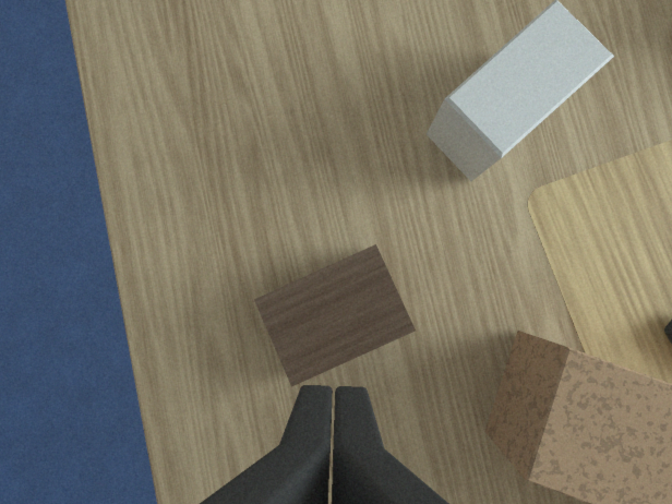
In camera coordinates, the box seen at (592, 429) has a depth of 15.7 centimeters.
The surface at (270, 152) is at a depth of 22.3 centimeters.
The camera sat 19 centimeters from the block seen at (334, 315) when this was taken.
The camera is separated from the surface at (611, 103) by 21.6 centimeters.
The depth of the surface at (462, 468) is 20.7 centimeters.
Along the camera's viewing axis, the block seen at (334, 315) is 19 centimeters out.
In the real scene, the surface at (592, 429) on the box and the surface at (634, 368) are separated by 7.5 centimeters, point to point.
